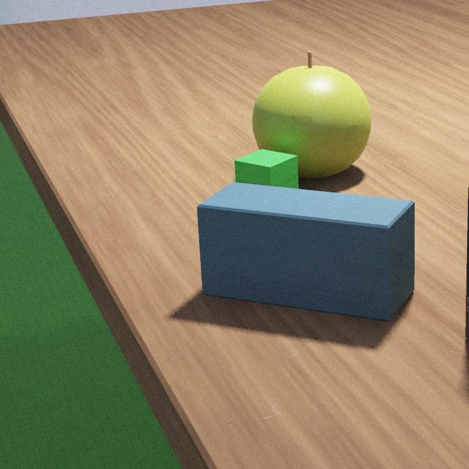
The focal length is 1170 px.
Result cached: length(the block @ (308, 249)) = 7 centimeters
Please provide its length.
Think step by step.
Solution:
Actual span = 7.0 cm (given)
No estimate is needed, so the answer is 7.0 cm.
